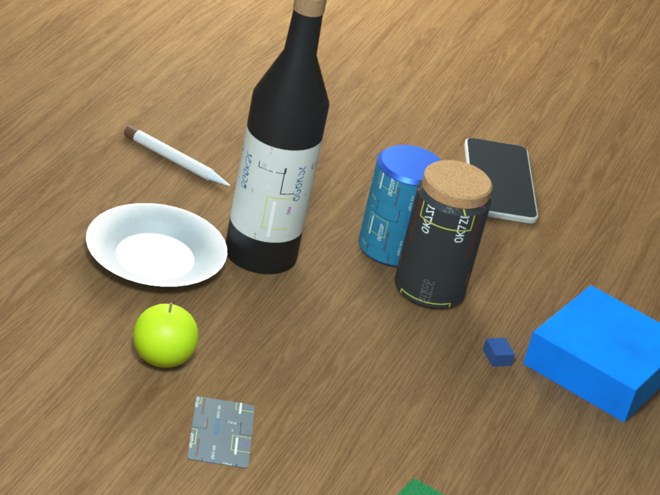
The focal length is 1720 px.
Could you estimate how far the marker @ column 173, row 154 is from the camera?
roughly 188 cm
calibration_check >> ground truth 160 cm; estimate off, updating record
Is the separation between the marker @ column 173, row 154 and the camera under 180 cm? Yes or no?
yes
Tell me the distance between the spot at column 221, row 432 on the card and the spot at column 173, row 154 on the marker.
roughly 38 cm
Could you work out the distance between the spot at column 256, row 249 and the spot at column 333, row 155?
roughly 23 cm
